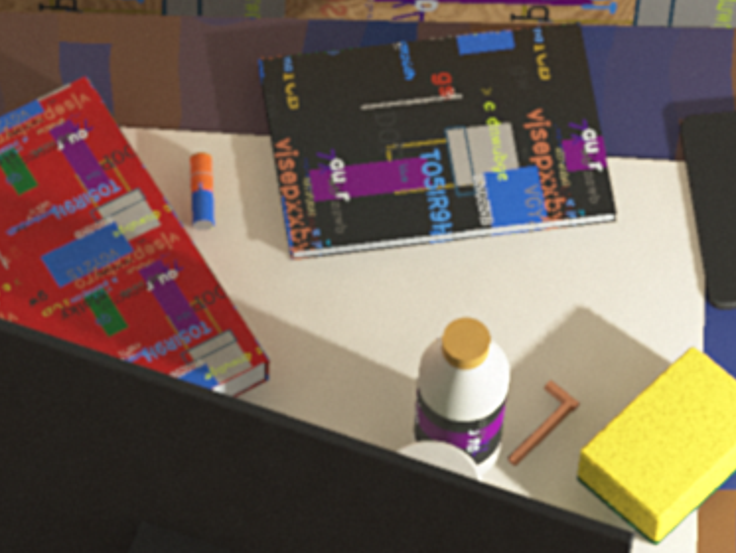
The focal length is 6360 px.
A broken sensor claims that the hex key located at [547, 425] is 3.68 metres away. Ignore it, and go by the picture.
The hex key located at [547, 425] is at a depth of 4.01 metres.
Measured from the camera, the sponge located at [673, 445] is 3.97 metres away.
